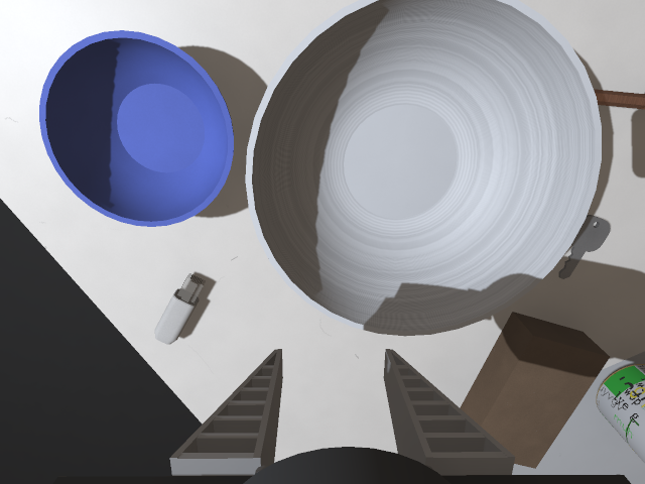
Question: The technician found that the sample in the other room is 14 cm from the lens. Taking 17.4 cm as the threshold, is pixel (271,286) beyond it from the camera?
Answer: yes

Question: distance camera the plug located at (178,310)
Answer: Its depth is about 26.6 cm.

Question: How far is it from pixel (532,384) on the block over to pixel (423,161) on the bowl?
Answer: 16.5 cm or so.

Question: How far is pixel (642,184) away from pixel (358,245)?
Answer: That's roughly 18 cm.

